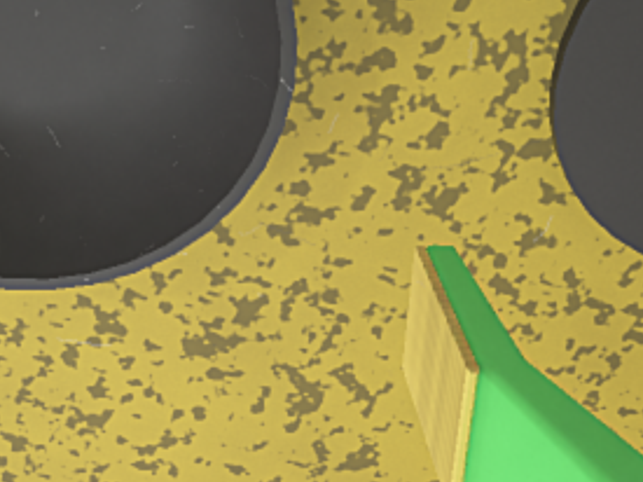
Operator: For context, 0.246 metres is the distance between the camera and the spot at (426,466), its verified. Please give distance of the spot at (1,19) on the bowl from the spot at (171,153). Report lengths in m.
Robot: Approximately 0.038 metres
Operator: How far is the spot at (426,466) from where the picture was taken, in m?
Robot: 0.246 metres
